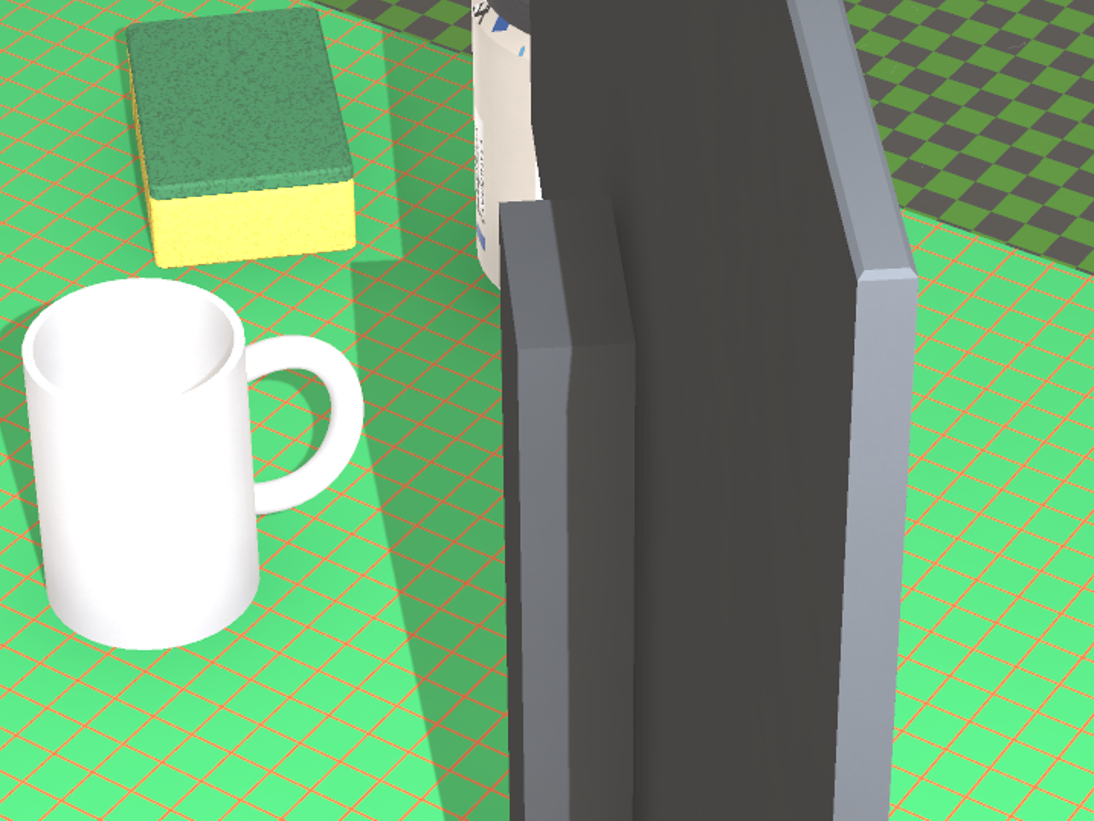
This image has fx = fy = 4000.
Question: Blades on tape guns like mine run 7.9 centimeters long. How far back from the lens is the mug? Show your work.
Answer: Actual size ~ 10.2 cm
Edge pixels: (36, 475), (357, 441)
Size in pixels = sqrt((357 - 36)**2 + (475 - 441)**2) = 323 px
Distance from the camera = focal length * actual size / size in pixels = 4000 * 10.2 / 323 = 126.3 cm
